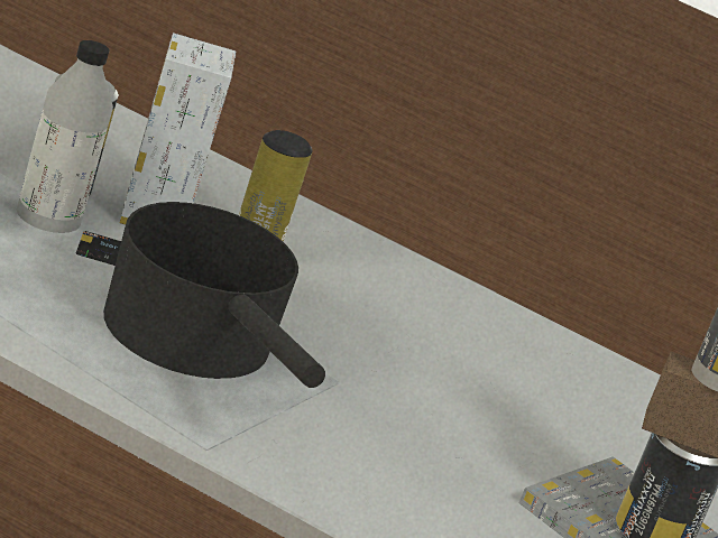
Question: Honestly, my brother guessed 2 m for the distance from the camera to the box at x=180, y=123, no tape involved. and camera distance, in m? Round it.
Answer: 2.3 m.

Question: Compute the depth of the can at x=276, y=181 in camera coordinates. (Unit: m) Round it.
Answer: 2.4 m.

